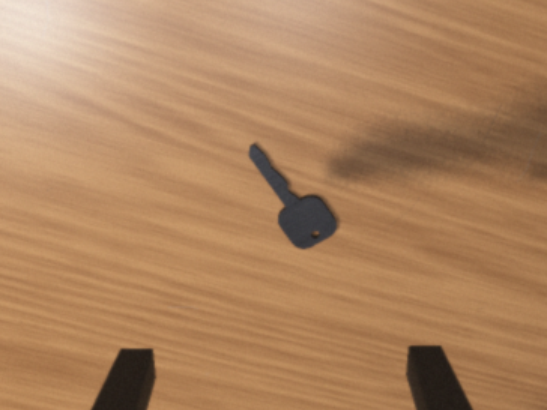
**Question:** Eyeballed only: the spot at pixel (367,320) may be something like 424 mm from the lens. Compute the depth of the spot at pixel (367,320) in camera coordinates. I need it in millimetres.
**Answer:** The depth is 304 mm.

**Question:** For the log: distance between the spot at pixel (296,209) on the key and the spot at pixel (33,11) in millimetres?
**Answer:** 135 mm

